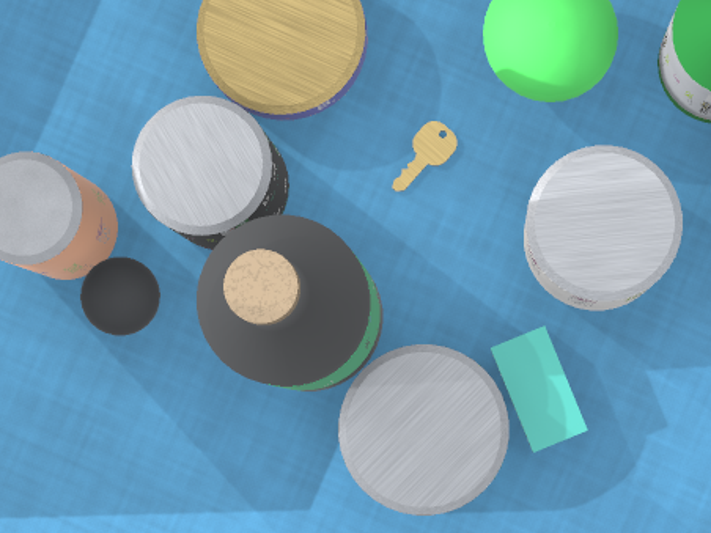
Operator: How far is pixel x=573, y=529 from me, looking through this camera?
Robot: 1.43 m
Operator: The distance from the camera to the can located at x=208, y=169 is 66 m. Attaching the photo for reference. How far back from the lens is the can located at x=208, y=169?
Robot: That 66 m doesn't fit this picture. I'd estimate 1.32 m.
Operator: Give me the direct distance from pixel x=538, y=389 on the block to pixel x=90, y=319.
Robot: 0.23 m
